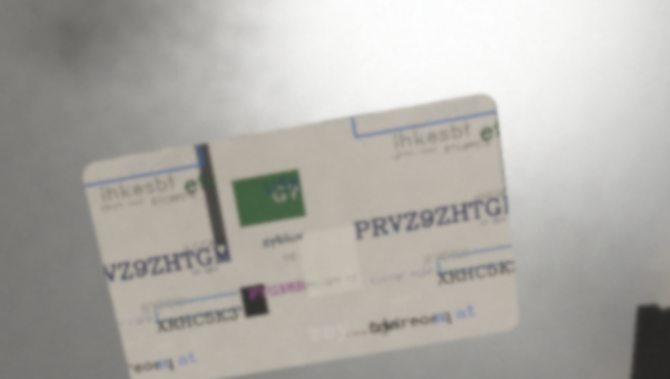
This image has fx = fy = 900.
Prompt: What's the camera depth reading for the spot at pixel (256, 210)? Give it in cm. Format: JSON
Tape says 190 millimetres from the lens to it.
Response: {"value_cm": 19}

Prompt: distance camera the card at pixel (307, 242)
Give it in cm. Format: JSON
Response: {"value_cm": 19.4}

